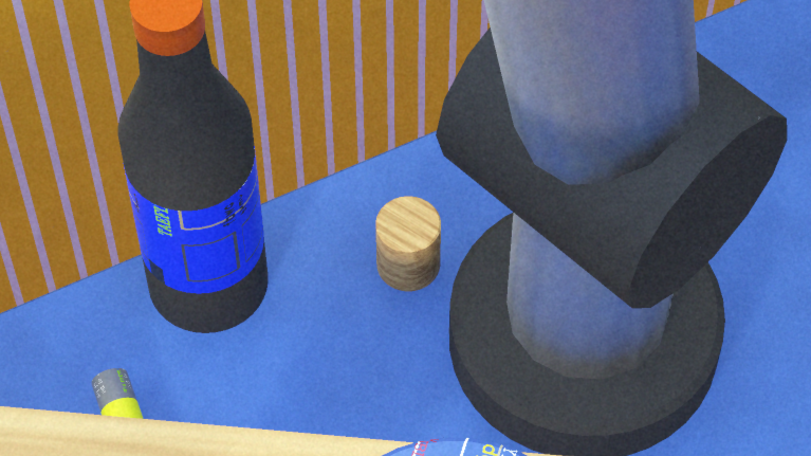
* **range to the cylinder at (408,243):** 1122 mm
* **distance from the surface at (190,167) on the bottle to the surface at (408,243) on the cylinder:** 145 mm
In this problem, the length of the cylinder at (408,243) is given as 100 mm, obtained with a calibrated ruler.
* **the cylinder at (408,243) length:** 100 mm
